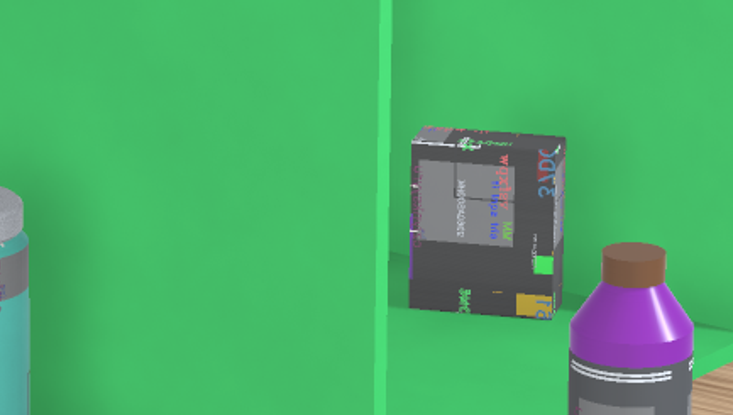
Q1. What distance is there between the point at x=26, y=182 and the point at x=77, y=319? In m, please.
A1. Roughly 0.07 m.

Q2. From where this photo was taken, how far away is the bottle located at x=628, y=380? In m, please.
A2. Roughly 2.7 m.

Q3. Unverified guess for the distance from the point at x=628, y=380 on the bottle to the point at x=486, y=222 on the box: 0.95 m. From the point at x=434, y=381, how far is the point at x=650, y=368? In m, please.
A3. Roughly 0.19 m.

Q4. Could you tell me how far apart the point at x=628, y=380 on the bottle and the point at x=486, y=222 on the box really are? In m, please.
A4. Roughly 0.26 m.

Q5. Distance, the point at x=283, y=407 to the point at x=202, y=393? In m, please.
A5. Roughly 0.05 m.

